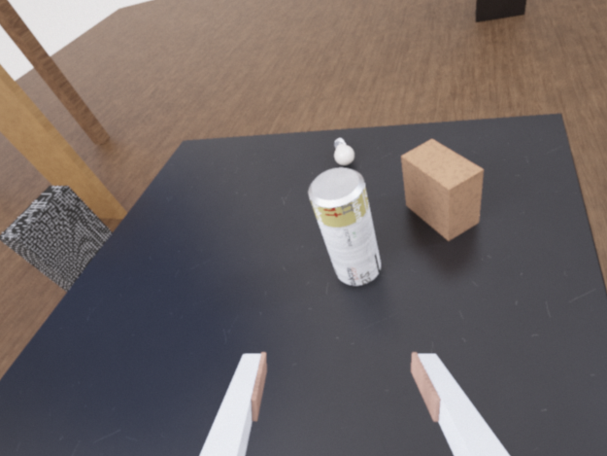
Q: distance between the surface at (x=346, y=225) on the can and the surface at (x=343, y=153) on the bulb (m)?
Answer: 0.234 m
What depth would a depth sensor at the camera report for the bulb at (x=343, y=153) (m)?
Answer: 0.56 m
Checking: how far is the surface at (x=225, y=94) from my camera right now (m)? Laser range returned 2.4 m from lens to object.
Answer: 2.4 m
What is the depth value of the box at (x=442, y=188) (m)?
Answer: 0.392 m
